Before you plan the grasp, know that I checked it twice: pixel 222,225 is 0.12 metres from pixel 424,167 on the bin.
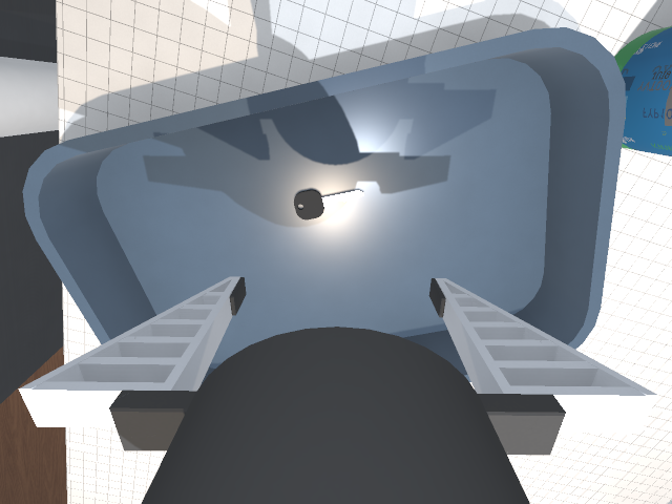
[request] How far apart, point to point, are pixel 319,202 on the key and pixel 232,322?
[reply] 0.103 metres
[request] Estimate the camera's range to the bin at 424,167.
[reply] 0.188 metres
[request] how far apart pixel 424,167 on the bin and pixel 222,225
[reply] 0.12 metres
